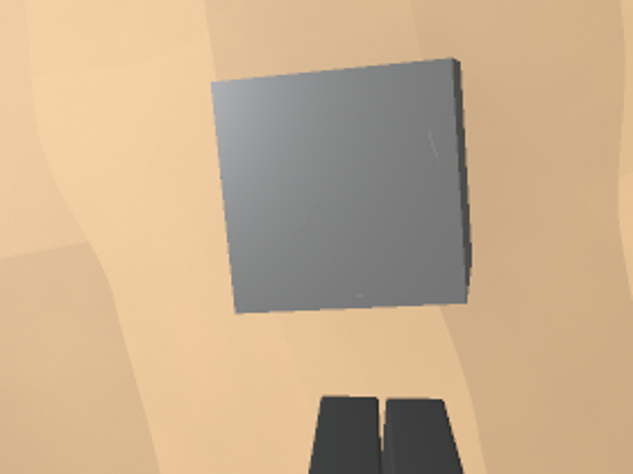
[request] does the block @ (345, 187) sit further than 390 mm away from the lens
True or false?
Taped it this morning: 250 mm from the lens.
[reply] False
